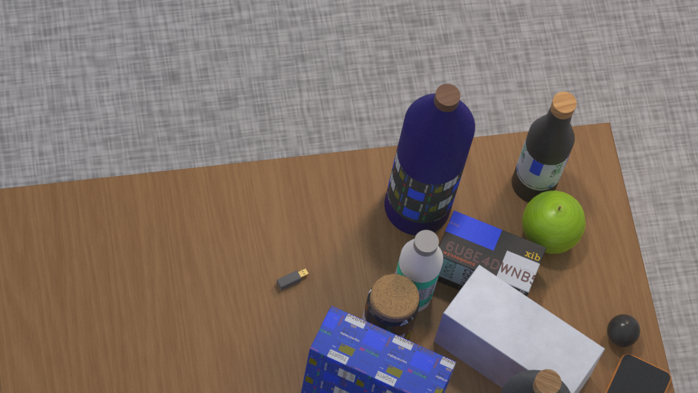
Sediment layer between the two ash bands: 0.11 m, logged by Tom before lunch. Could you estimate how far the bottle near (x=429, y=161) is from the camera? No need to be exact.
approx. 2.6 m
